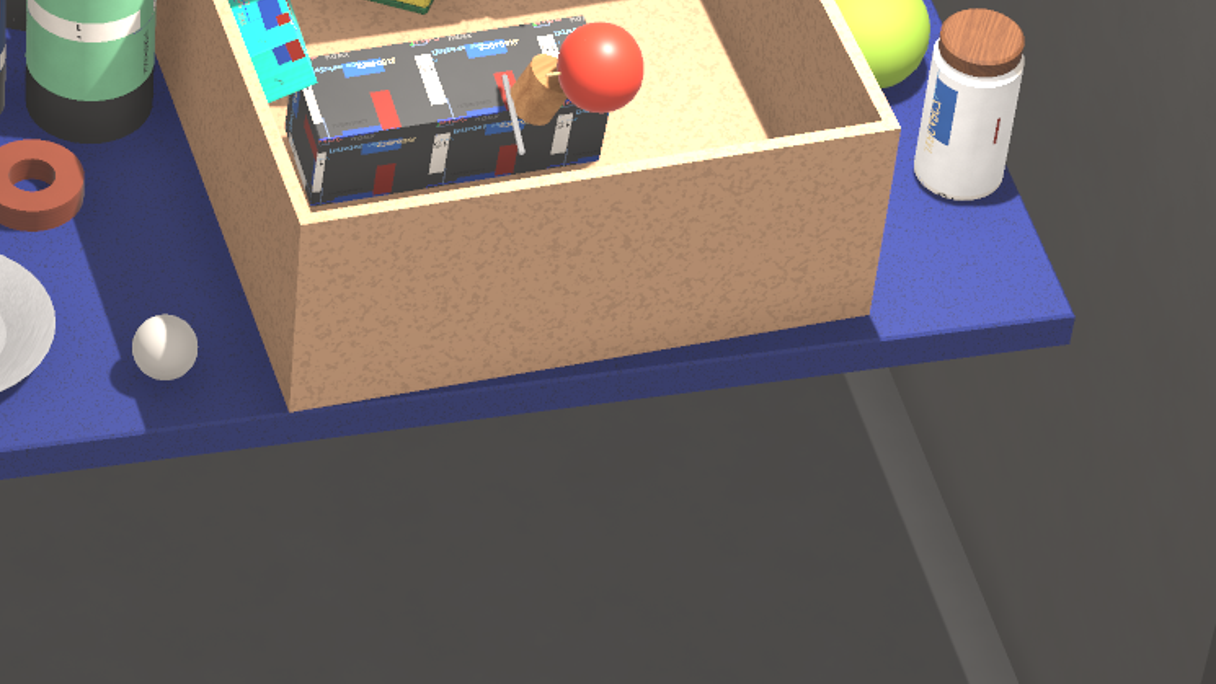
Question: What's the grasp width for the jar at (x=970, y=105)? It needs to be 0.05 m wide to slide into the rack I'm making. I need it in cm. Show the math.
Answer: Depth ≈ 345.0 cm
Edges: (926, 96), (1014, 113)
Span in the image = √((1014 - 926)² + (113 - 96)²) = 90 px
Focal length ≈ 5150 px
True span = depth × span in the image / focal length = 345.0 × 90 / 5150 = 6.0 cm
